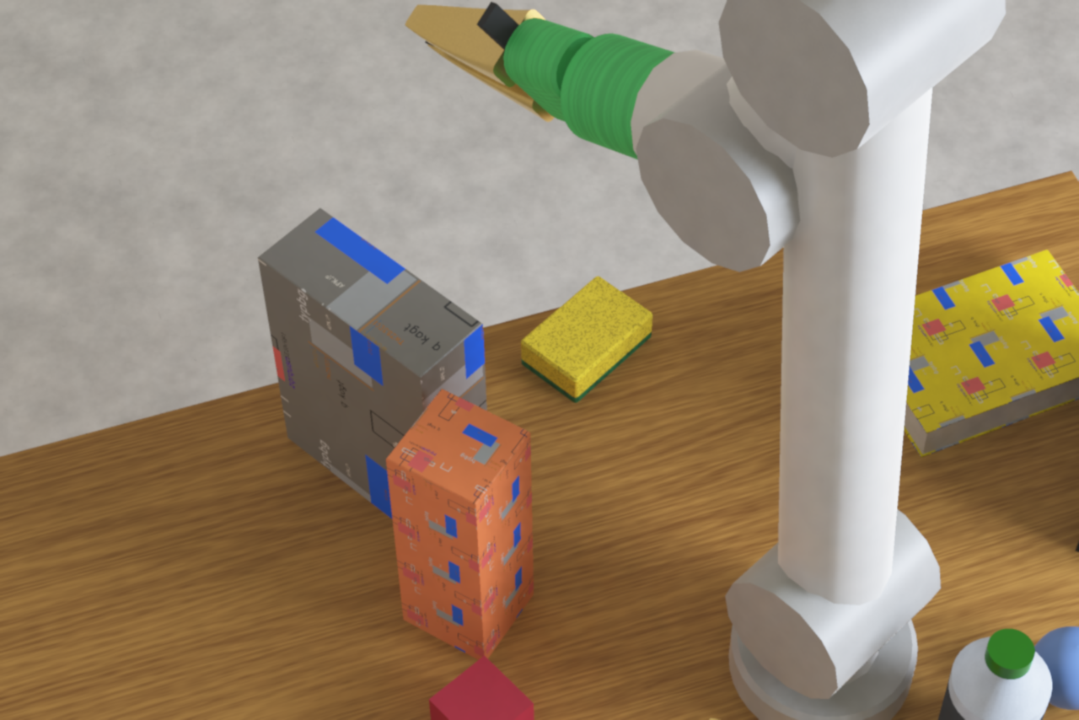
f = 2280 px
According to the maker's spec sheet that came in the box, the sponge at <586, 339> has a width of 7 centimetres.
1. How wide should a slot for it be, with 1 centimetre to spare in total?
8 centimetres
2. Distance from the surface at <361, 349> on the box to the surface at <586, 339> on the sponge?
29 centimetres
